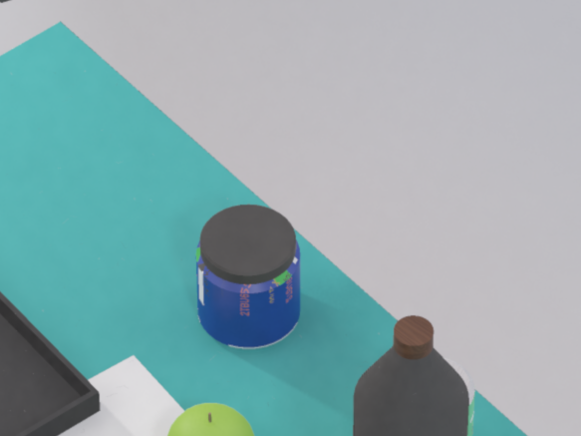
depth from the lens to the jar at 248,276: 3.2 metres
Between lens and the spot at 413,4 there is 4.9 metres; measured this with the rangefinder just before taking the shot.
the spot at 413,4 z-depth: 4.9 metres
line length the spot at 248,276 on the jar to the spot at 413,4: 1.7 metres
